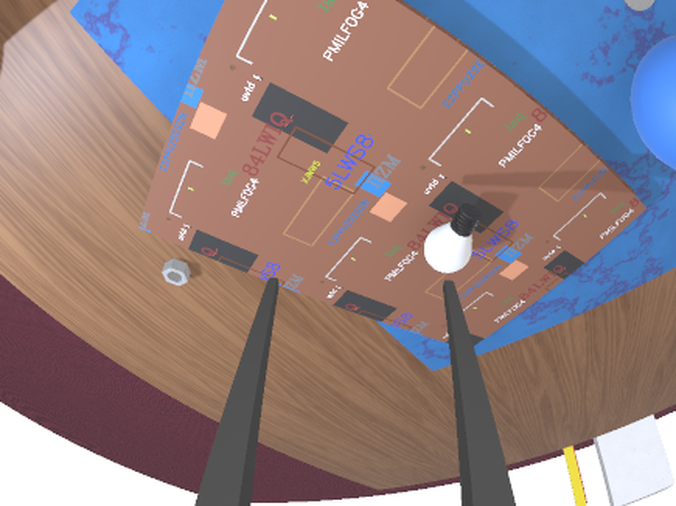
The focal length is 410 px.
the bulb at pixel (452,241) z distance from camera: 7.6 inches
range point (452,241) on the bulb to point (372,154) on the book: 2.2 inches
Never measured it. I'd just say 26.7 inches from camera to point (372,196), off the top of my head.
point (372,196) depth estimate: 7.8 inches
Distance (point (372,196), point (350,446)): 17.4 inches
